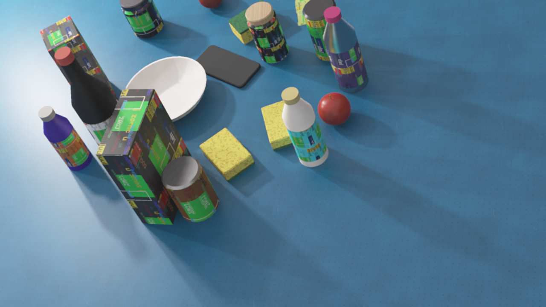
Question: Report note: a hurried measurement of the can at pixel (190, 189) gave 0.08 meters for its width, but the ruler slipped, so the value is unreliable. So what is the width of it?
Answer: around 0.07 meters

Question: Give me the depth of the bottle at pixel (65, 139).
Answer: around 1.75 meters

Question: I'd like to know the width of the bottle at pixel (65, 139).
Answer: around 0.05 meters

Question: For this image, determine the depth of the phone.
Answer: around 1.88 meters

